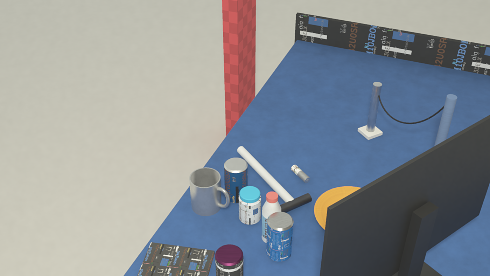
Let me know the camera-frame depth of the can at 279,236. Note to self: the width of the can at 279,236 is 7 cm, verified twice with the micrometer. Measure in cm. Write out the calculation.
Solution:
Physical span = 7.0 cm (your figure)
Edges: (266, 236), (292, 237)
Span in the image = √((292 - 266)² + (237 - 236)²) = 26 px
Focal length ≈ 580 px
Depth = focal length · physical span / span in the image = 580 · 7.0 / 26 = 156.2 cm
